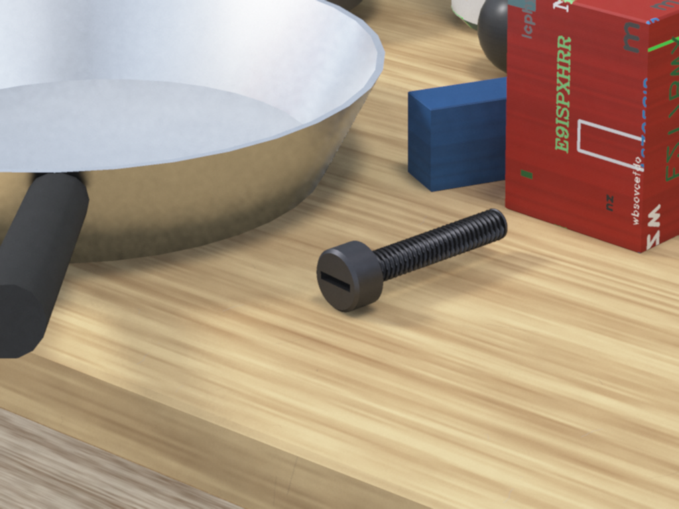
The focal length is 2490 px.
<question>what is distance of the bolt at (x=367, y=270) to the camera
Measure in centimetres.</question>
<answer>The bolt at (x=367, y=270) sits about 85 cm away.</answer>
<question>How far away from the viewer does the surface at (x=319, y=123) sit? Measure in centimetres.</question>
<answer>90.5 cm or so.</answer>
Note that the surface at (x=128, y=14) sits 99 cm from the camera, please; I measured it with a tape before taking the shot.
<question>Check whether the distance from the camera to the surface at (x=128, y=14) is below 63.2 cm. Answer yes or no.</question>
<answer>No</answer>
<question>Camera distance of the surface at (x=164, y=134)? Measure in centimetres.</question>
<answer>It's 92.9 cm away.</answer>
